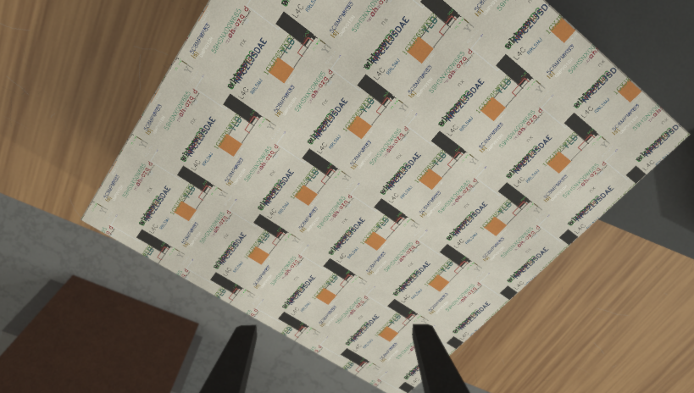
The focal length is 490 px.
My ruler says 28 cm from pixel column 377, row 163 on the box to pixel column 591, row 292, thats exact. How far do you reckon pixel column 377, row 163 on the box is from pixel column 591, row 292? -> 28 cm.
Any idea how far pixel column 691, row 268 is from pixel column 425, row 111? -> 32.8 cm.
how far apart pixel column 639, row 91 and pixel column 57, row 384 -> 149.5 cm.
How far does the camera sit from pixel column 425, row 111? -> 30 cm.
